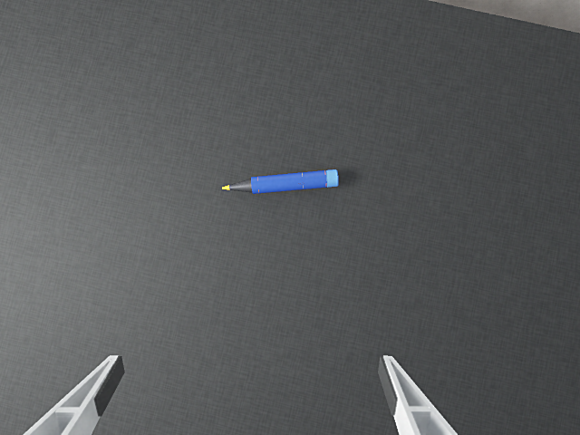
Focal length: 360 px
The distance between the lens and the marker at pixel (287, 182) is 13.2 inches.
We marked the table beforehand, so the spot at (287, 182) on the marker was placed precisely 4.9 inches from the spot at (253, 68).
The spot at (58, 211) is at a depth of 14 inches.
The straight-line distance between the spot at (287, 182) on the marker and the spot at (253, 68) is 4.9 inches.
